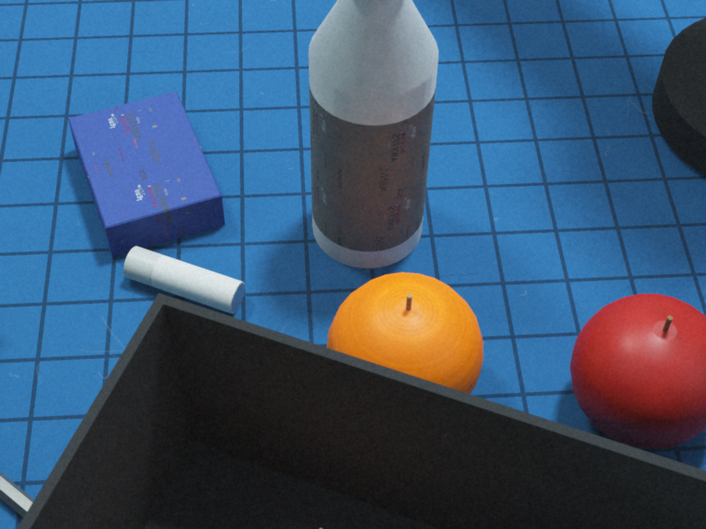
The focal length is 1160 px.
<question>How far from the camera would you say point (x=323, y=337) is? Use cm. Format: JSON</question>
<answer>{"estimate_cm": 62.2}</answer>
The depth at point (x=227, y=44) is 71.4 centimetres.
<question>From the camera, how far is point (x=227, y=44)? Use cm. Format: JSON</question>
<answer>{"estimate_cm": 71.4}</answer>
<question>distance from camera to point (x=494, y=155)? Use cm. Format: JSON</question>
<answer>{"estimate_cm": 66}</answer>
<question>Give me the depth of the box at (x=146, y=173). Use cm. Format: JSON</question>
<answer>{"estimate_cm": 61.4}</answer>
